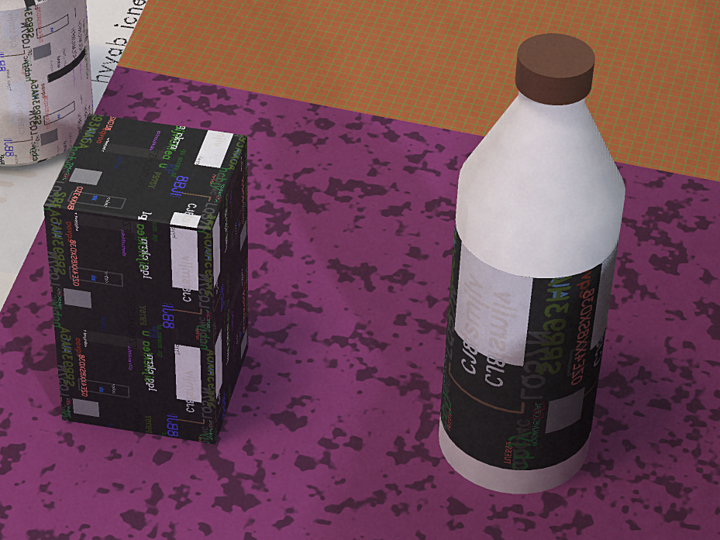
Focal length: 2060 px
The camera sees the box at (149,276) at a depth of 86.5 cm.
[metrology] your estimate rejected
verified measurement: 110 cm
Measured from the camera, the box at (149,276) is 110 cm away.
